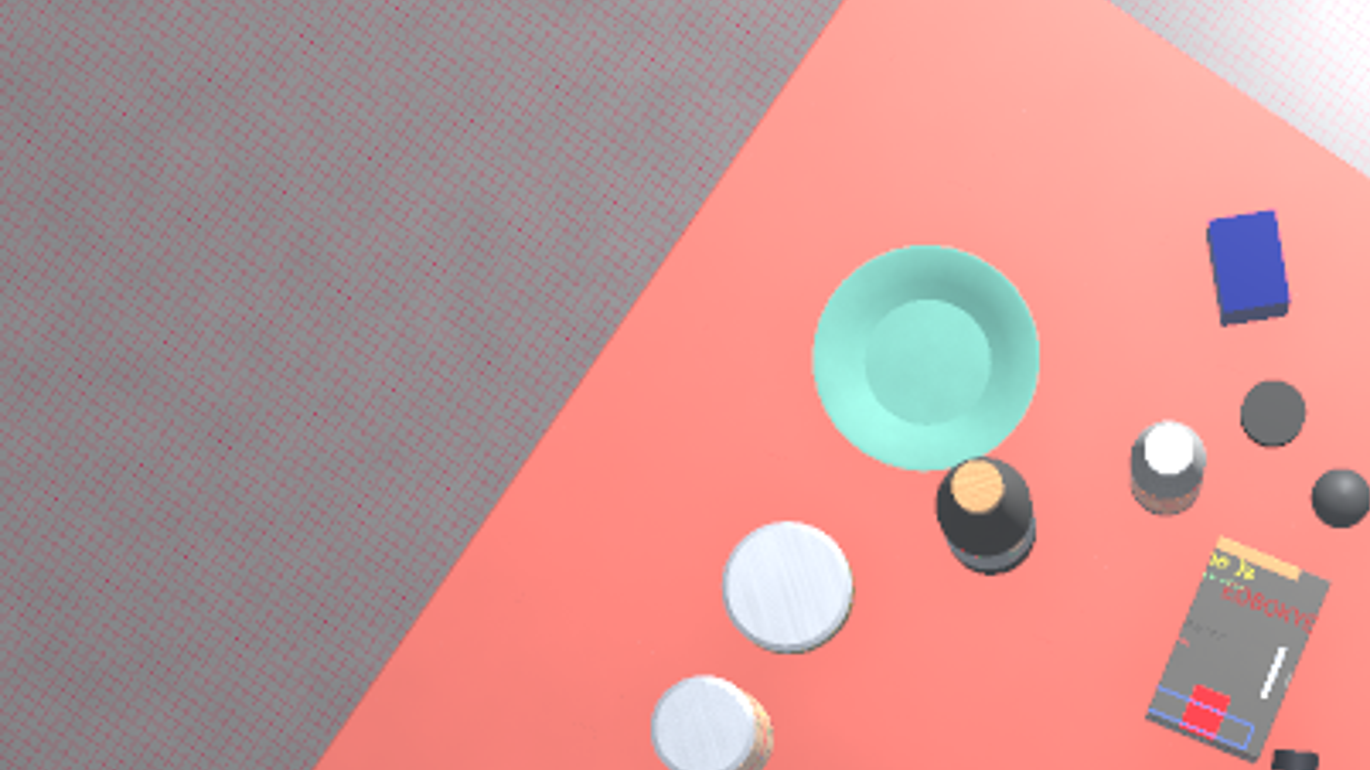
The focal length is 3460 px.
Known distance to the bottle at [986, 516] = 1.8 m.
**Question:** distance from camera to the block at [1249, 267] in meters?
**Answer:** Approximately 1.93 m.

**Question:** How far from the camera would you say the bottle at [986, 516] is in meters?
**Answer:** 1.8 m.

